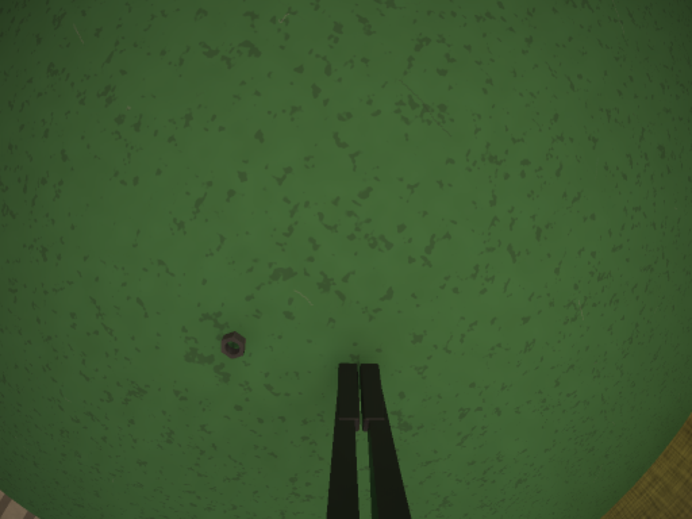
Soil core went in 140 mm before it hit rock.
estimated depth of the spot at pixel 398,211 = 124 mm
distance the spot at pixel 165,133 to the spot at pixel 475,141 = 120 mm
